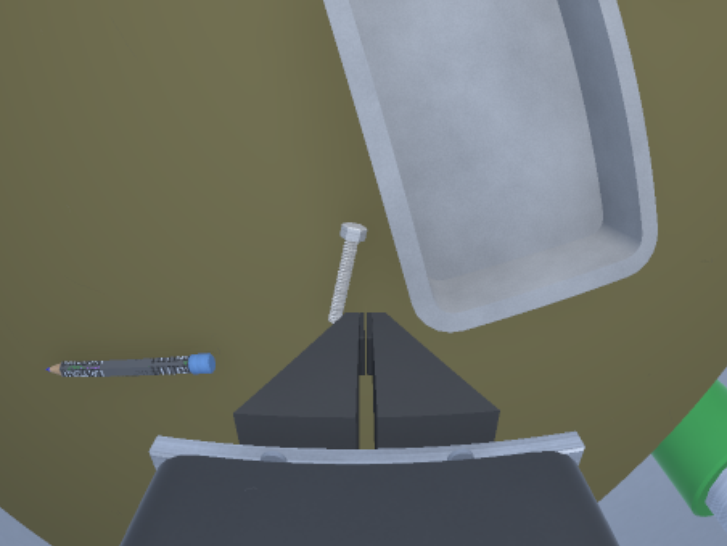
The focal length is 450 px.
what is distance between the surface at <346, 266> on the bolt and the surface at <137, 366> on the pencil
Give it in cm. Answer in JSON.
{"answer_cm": 12.3}
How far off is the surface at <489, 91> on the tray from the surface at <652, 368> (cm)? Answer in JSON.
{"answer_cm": 18.1}
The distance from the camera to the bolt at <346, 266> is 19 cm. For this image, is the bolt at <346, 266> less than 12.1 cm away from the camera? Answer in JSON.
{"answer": false}
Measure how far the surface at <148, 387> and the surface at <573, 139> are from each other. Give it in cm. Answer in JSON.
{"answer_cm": 24.9}
